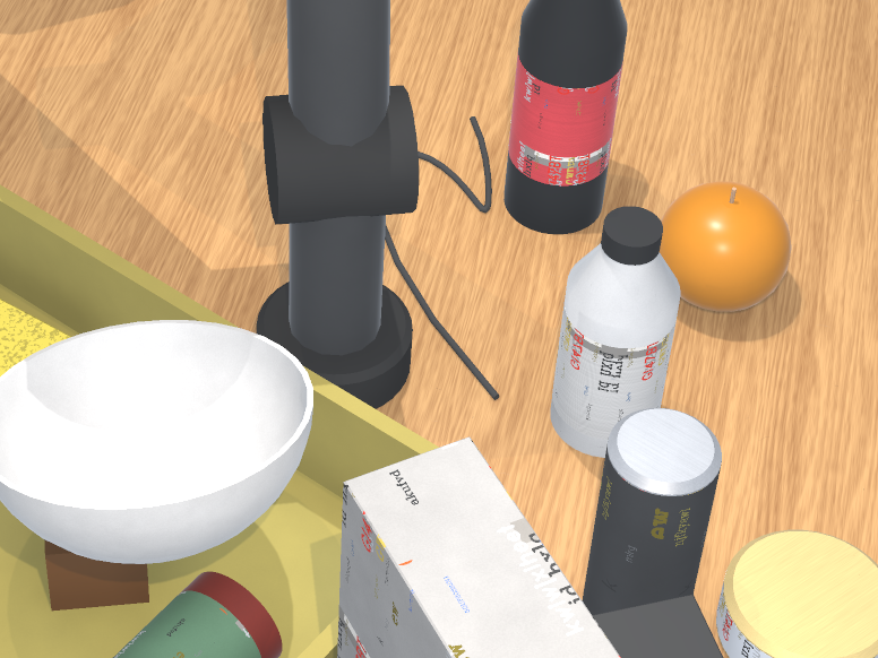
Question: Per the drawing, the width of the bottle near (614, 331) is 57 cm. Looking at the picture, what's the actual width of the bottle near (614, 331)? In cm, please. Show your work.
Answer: 57 cm can't be right, so I'll go by the picture.
Depth ≈ 114.3 cm
Endpoints: (561, 323), (672, 339)
Size in the image = √((672 − 561)² + (339 − 323)²) = 112 px
Focal length ≈ 2200 px
Real size = depth × size in the image ÷ focal length = 114.3 × 112 ÷ 2200 = 5.8 cm
